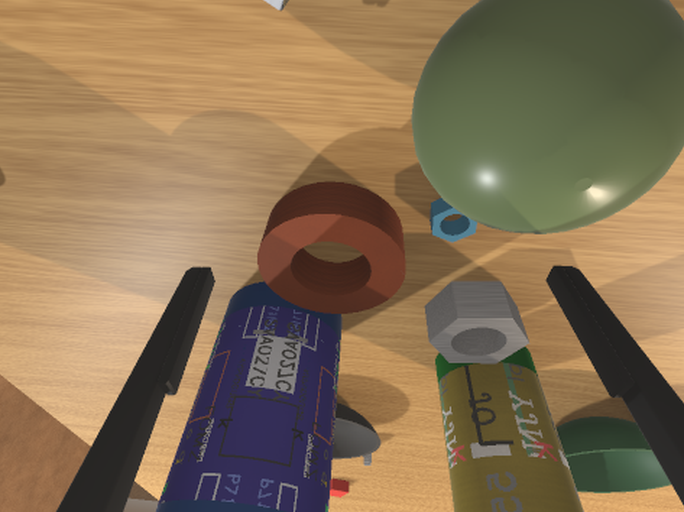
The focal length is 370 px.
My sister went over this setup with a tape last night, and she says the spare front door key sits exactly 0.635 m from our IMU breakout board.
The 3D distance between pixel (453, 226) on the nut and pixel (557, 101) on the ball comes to 0.087 m.
